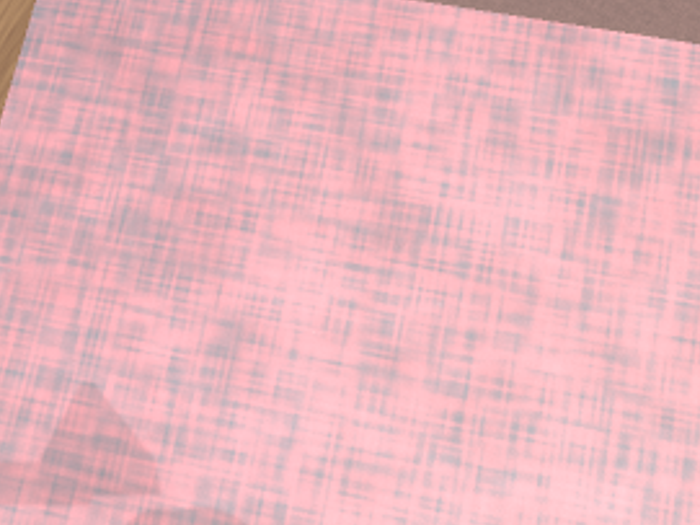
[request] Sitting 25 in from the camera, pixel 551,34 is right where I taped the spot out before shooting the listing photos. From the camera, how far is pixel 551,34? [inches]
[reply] 25
